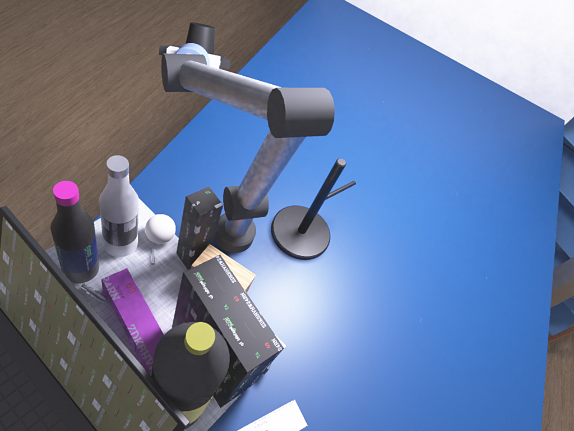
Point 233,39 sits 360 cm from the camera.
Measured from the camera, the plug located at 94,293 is 103.6 cm away.
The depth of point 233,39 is 360 cm.
